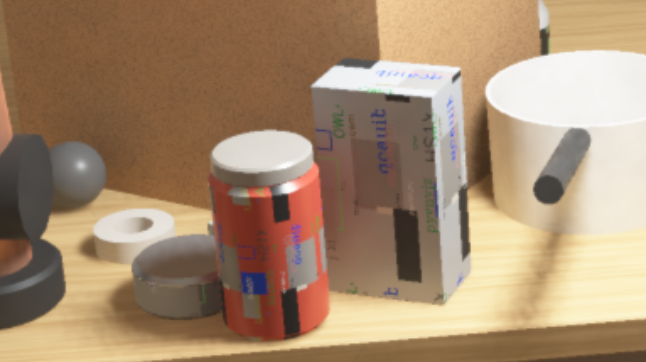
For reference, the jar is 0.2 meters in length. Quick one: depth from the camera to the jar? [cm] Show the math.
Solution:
Real span = 20.0 cm (your figure)
Opposite edges: (258, 131), (279, 339)
Apparent span = √((279 − 258)² + (339 − 131)²) = 209 px
Focal length ≈ 2110 px
Distance = focal length × real span / apparent span = 2110 × 20.0 / 209 = 201.9 cm
